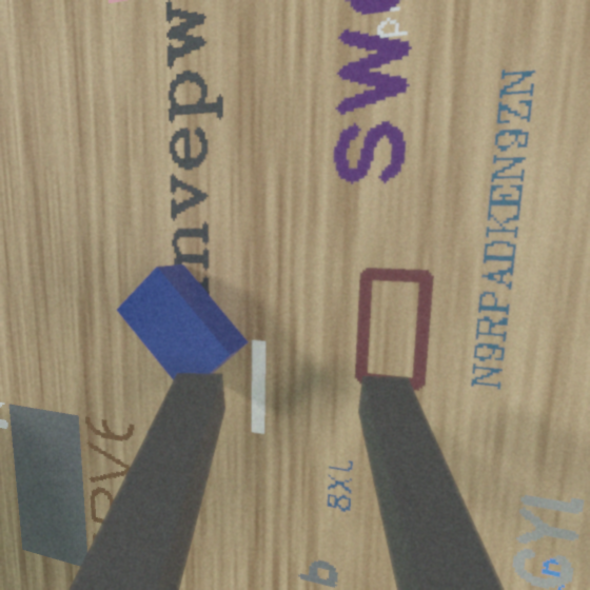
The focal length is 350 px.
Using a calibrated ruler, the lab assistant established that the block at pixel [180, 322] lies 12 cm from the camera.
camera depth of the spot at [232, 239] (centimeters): 12.9
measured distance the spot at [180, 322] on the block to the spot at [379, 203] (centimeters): 7.8
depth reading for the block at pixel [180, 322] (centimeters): 12
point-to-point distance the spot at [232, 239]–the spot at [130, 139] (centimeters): 5.6
